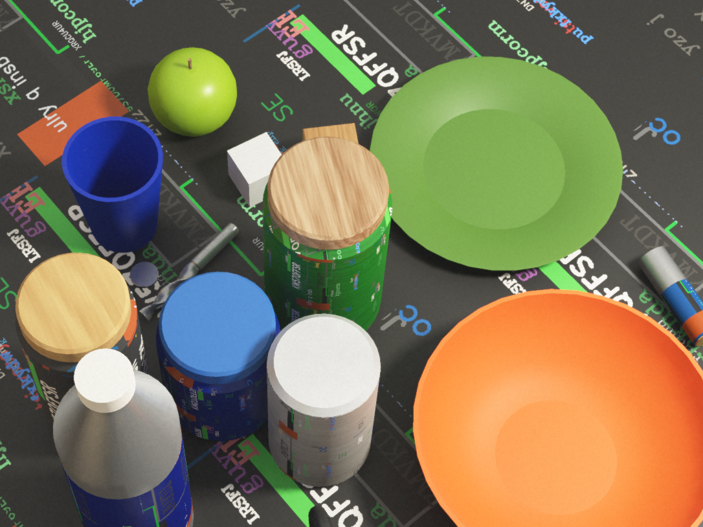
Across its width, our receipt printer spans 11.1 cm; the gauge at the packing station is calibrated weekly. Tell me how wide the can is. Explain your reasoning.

Distance ≈ 89.3 cm
Edges: (267, 400), (375, 400)
Size in pixels = 375 - 267 = 108 px
Focal length ≈ 1530 px
Real size = distance * size in pixels / focal length = 89.3 * 108 / 1530 = 6.3 cm
